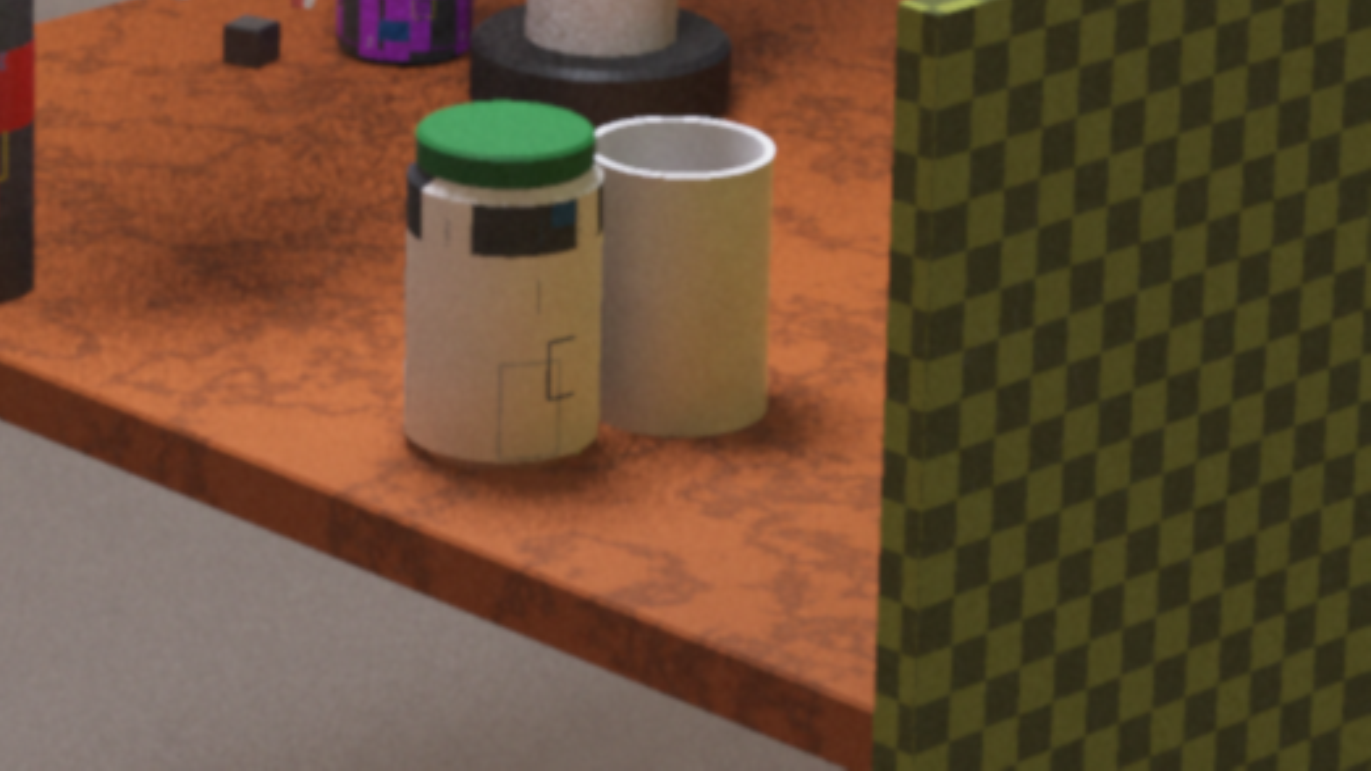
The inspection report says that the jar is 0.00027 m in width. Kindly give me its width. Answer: About 0.08 m, going by the photo. Is 0.00027 m a typo?
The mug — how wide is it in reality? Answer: Roughly 0.07 m
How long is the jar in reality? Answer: Roughly 0.15 m
